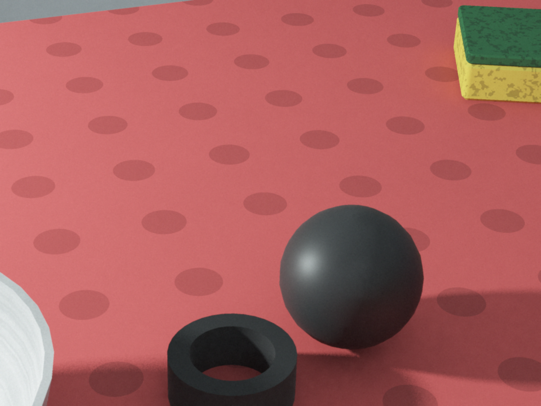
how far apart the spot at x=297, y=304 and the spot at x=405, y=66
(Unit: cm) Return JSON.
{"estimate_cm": 28.5}
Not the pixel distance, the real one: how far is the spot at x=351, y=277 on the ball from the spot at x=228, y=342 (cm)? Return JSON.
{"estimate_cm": 5.6}
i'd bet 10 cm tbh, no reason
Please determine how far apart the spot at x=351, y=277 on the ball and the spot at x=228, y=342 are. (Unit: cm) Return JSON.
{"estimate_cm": 5.6}
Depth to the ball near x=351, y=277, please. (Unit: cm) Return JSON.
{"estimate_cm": 44.2}
